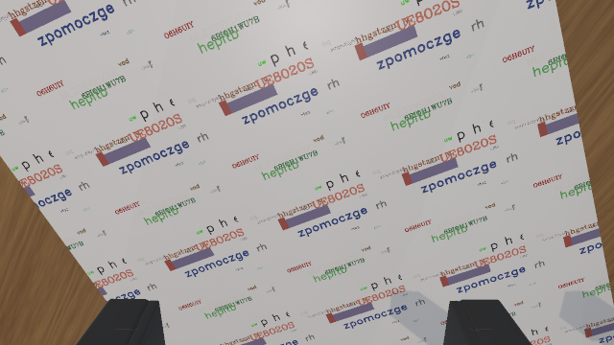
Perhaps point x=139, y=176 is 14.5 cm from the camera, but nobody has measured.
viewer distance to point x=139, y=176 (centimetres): 18.5
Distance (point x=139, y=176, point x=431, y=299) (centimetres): 13.6
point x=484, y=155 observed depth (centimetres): 18
